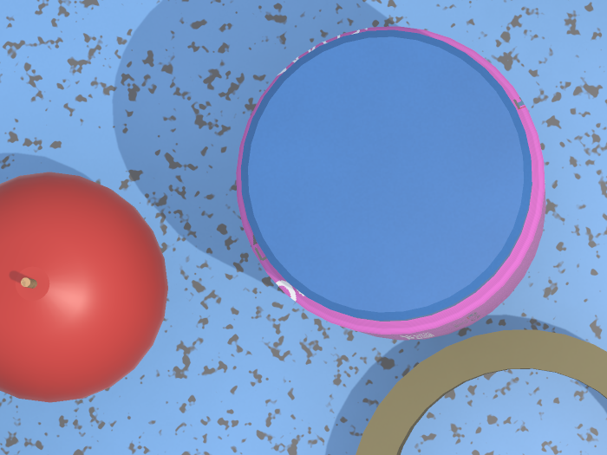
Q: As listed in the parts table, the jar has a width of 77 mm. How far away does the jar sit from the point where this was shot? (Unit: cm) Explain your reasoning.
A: Physical span = 7.7 cm (your figure)
Edge pixels: (237, 189), (544, 177)
Span in the image = √((544 − 237)² + (189 − 177)²) = 307 px
Focal length ≈ 2900 px
Distance = focal length × physical span ÷ span in the image = 2900 × 7.7 ÷ 307 = 72.7 cm
